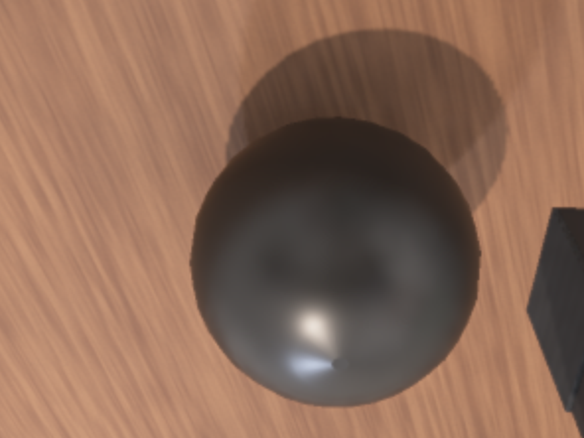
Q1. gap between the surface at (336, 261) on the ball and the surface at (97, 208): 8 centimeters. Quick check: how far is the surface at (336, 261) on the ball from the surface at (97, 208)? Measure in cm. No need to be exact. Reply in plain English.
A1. I get 8 centimeters.

